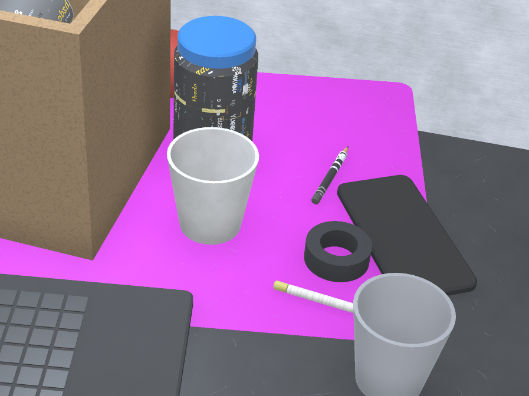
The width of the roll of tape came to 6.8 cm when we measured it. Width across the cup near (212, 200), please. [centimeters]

8.5 cm

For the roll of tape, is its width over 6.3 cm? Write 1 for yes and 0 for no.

1

